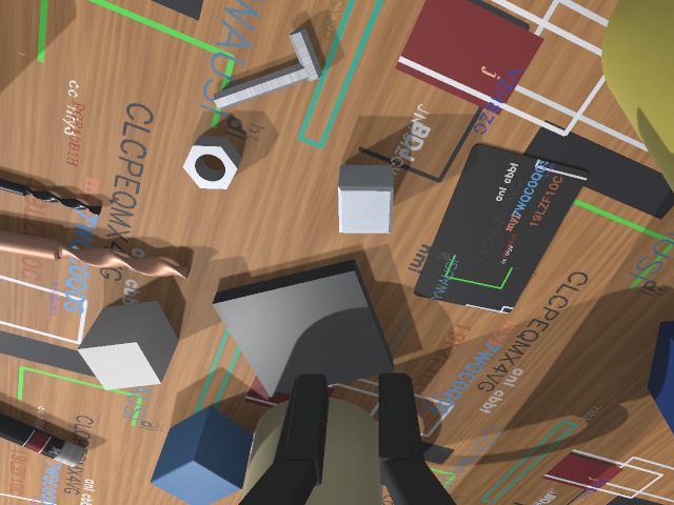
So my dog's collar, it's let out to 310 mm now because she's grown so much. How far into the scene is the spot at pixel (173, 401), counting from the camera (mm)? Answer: The camera is separated from the spot at pixel (173, 401) by 319 mm.
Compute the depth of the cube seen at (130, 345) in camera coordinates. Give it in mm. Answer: Measured from the camera, the cube seen at (130, 345) is 249 mm away.
